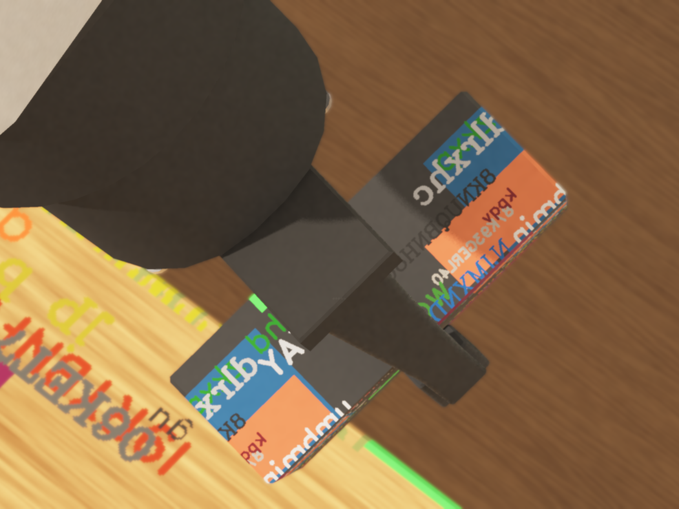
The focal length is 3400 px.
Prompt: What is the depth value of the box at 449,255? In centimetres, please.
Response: Roughly 64.2 centimetres.

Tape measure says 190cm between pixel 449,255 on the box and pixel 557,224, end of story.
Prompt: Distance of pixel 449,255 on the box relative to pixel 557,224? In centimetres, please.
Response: 190 centimetres.

